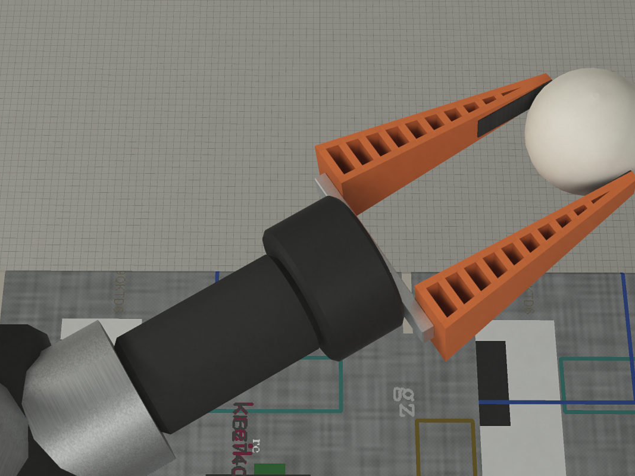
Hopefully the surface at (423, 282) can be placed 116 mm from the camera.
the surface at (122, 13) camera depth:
1597 mm
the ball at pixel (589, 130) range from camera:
511 mm
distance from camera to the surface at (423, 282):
492 mm
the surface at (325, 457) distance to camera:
751 mm
